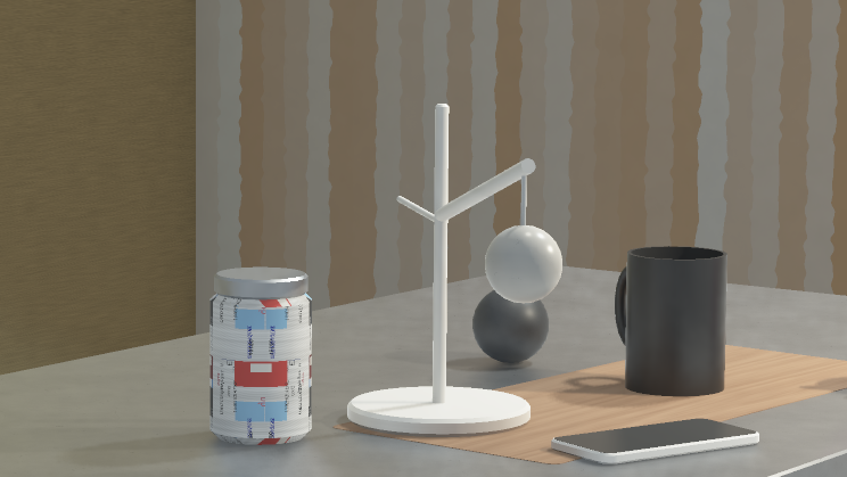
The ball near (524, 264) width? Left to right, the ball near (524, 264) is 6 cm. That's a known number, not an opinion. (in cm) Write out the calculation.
Actual span = 6.0 cm (your figure)
There's nothing to calculate: the width is 6.0 cm.
